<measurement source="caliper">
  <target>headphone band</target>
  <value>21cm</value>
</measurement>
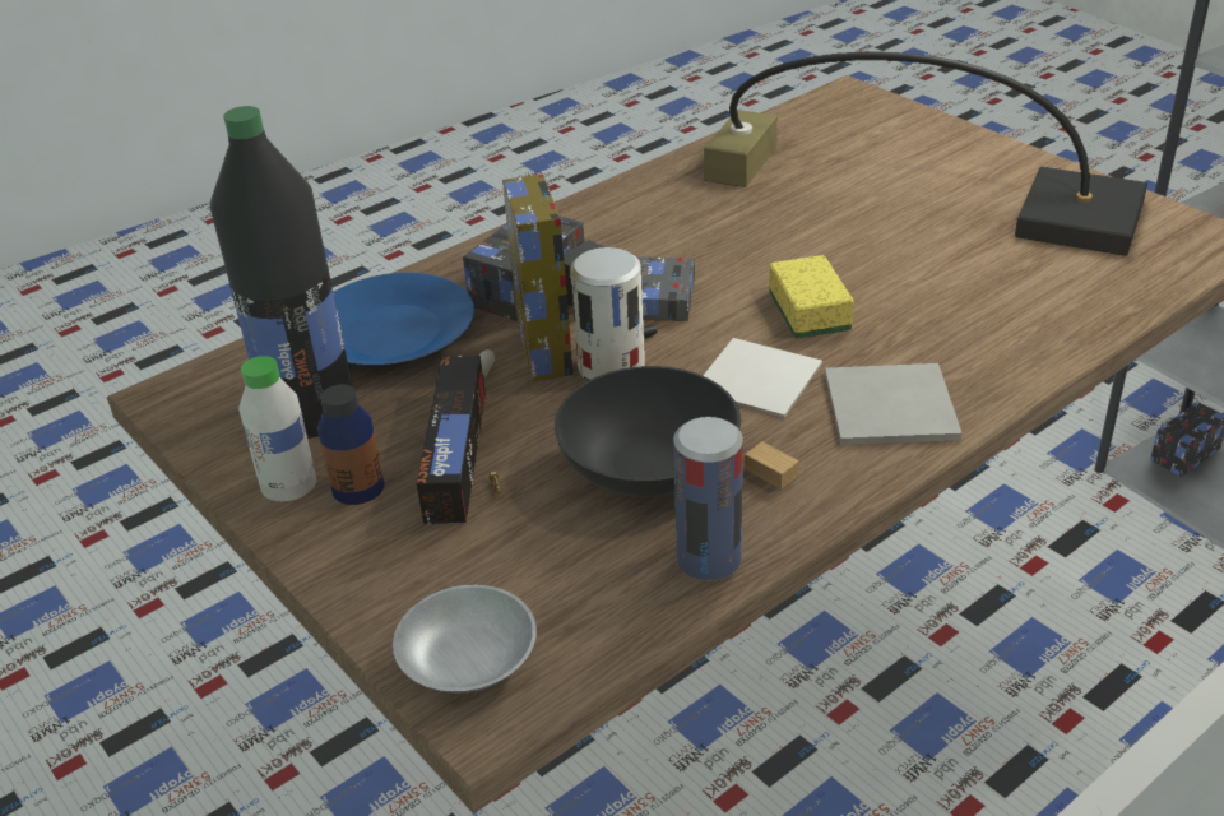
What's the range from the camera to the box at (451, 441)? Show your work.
Real size ≈ 4.6 cm
Edge pixels: (426, 436), (476, 443)
Size in the image = √((476 - 426)² + (443 - 436)²) = 50 px
Focal length ≈ 1350 px
Depth = focal length · real size / size in the image = 1350 · 4.6 / 50 = 124.2 cm
